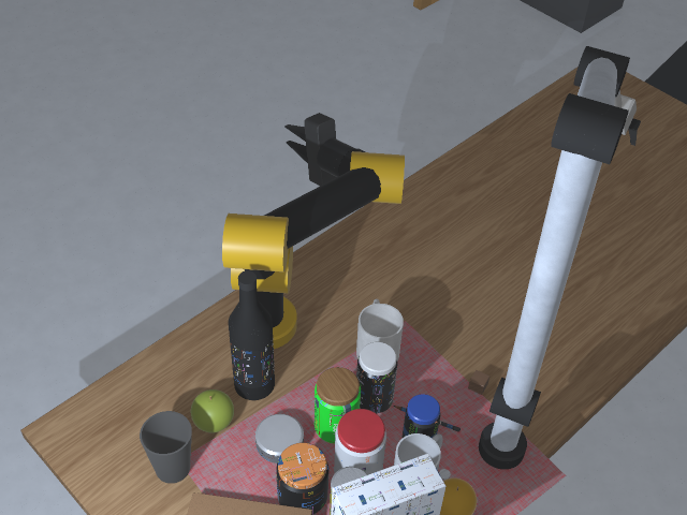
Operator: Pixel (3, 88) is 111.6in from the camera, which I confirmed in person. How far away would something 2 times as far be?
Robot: 223.2in
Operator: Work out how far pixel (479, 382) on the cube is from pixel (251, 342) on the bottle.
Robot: 14.4in
